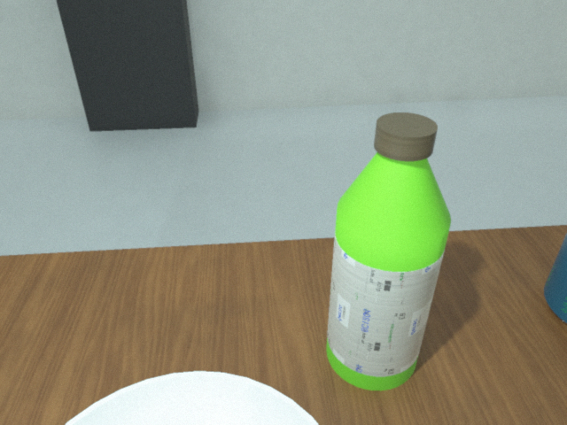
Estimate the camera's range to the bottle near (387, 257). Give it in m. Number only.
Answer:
0.247
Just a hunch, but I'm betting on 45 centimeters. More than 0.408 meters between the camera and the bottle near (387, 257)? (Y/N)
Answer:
N
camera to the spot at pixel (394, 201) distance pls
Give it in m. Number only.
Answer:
0.24
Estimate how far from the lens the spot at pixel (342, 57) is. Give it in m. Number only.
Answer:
2.764
